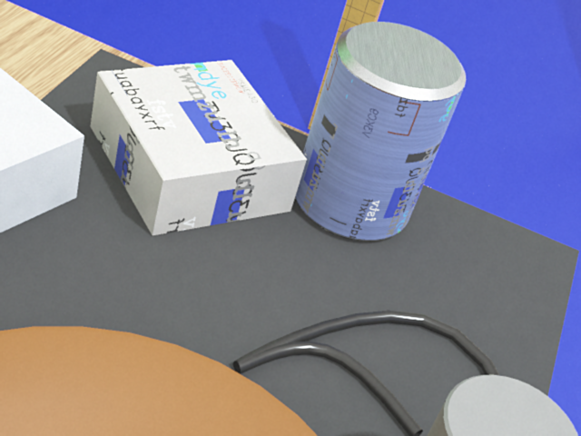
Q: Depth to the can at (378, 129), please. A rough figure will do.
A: Approx. 0.53m.
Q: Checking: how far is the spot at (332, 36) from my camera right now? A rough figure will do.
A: Approx. 2.33m.
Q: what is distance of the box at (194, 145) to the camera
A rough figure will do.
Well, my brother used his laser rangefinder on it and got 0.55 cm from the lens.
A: Roughly 0.55m. The 0.55 cm figure must have the wrong number or unit.
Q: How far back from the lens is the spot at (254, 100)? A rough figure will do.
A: Approx. 0.6m.
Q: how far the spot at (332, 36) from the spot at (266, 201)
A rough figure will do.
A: Approx. 1.8m.
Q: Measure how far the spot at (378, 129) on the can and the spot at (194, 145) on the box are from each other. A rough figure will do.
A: Approx. 0.1m.
